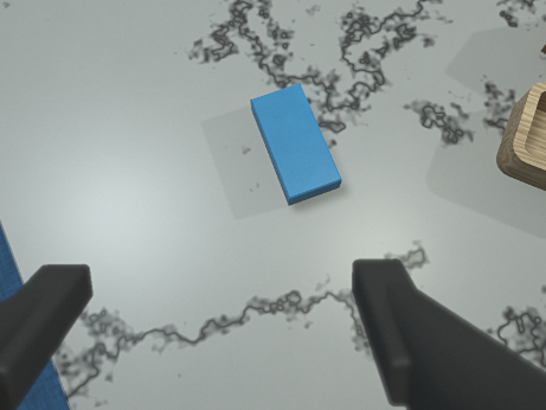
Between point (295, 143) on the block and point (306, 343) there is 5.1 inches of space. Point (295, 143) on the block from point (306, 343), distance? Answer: 5.1 inches
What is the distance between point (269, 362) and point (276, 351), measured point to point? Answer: 0.3 inches
